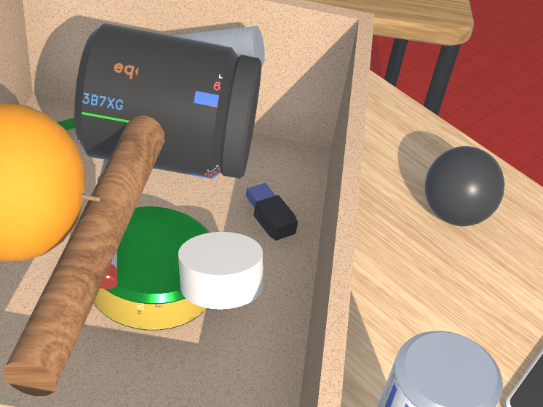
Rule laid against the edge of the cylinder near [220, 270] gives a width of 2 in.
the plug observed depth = 26 in.
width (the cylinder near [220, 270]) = 2 in.
